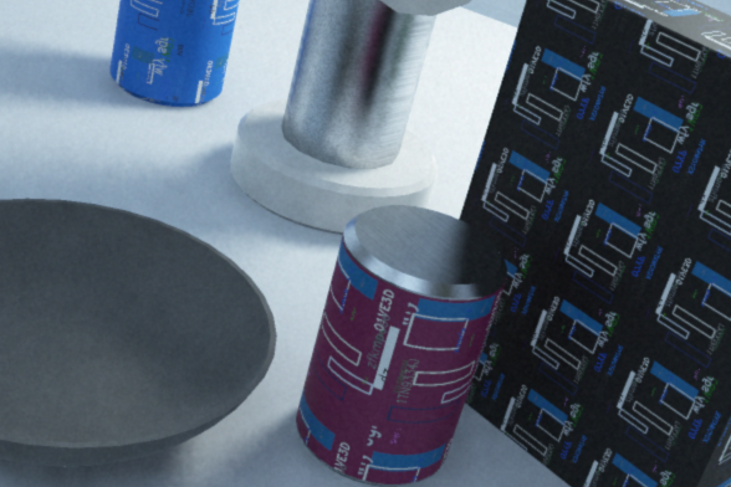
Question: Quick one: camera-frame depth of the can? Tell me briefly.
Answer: Estimated at 48.9 cm.

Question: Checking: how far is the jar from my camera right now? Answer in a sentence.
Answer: I'd estimate 79.8 cm.

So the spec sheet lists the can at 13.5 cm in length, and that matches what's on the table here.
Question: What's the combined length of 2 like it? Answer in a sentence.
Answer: That would be 27 cm.

